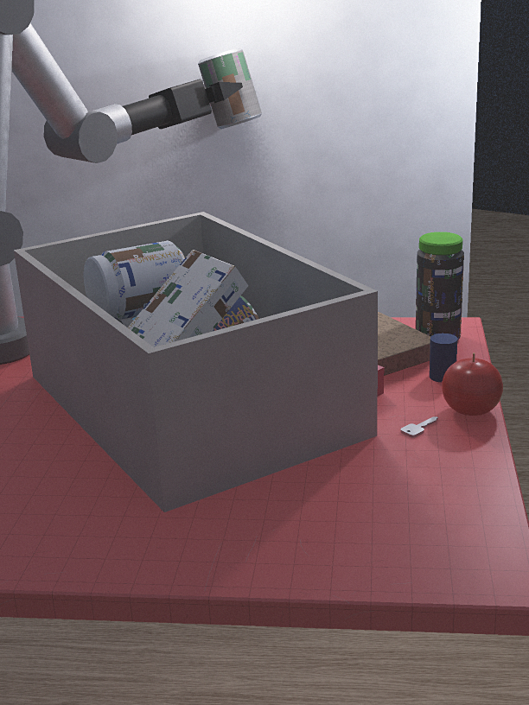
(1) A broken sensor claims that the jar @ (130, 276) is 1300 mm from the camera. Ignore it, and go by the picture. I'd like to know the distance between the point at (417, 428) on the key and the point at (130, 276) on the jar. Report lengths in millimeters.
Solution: 358
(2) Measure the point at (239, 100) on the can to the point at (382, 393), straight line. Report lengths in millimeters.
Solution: 593
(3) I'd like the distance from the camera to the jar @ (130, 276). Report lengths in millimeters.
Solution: 1075
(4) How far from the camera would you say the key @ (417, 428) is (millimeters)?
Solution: 1080
